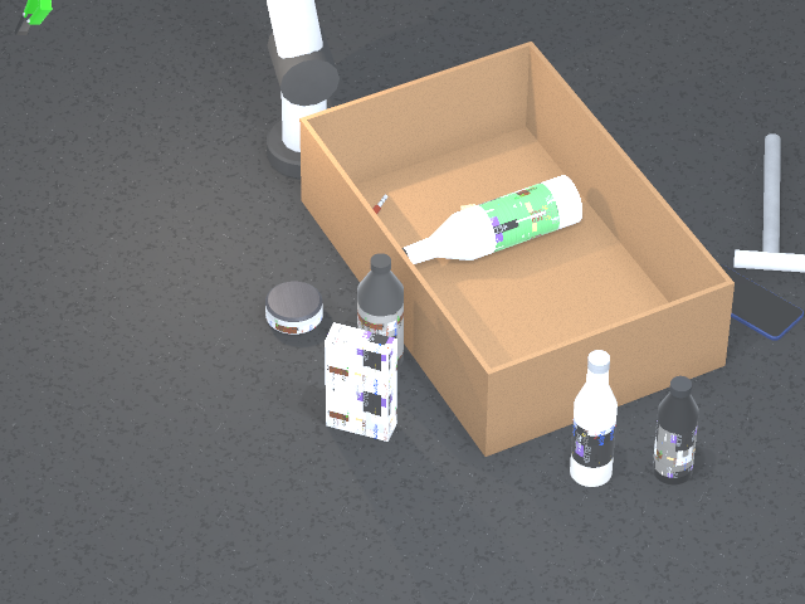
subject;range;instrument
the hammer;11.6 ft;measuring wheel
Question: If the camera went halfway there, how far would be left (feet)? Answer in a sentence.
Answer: That comes to 5.8 ft.

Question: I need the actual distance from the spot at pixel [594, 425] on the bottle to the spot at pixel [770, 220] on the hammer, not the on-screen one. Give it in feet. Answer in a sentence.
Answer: The Euclidean distance from the spot at pixel [594, 425] on the bottle to the spot at pixel [770, 220] on the hammer measures 1.5 ft.

